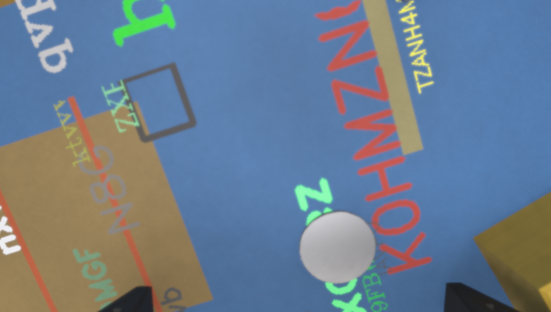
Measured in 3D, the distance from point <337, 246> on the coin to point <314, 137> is 3.5 centimeters.
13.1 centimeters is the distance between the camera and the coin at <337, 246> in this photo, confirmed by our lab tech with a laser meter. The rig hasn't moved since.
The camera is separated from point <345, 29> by 12 centimeters.
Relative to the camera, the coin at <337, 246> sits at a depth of 13.1 centimeters.
